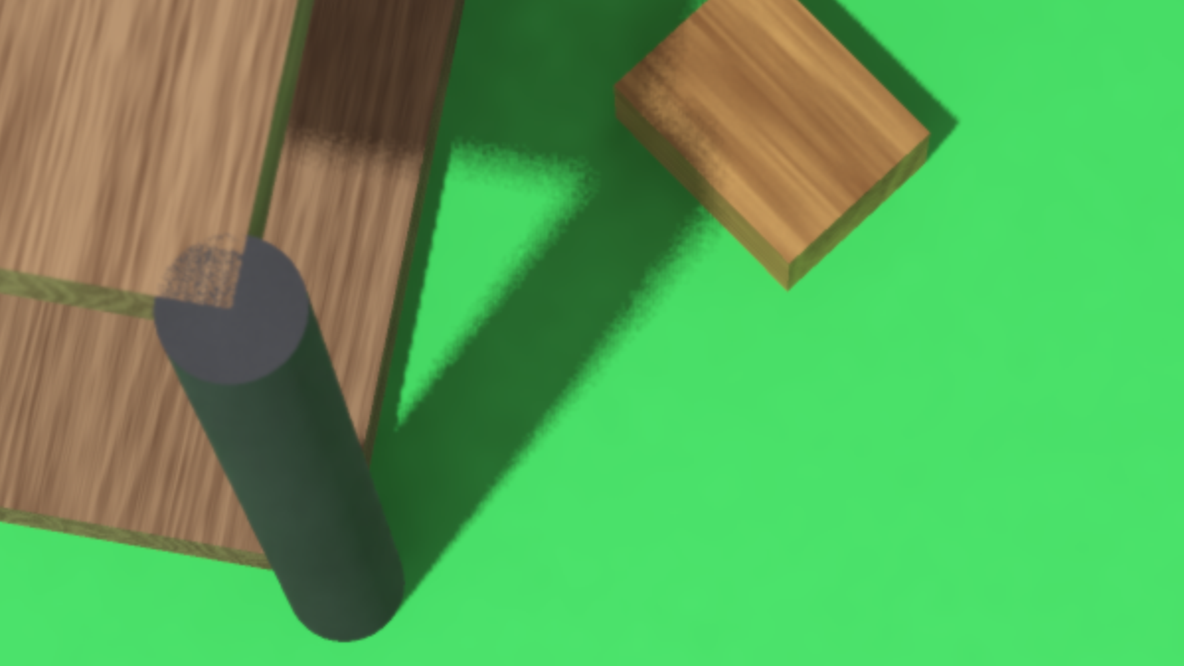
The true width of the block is 4.9 cm.
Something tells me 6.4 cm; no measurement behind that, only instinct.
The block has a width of 4.9 cm.
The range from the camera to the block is 86.1 cm.
